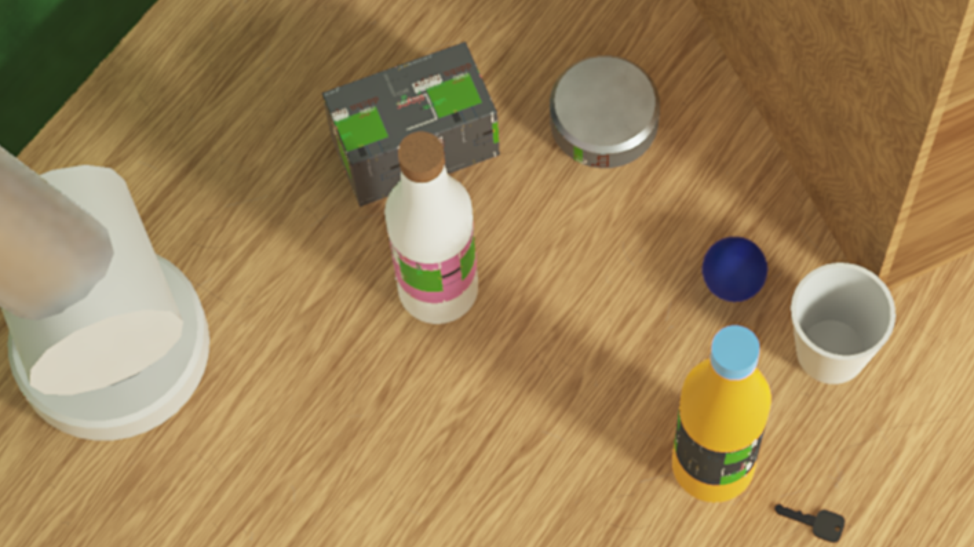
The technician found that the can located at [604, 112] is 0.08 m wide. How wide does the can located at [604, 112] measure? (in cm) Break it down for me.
Real span = 8.0 cm (your figure)
Answer: 8.0 cm
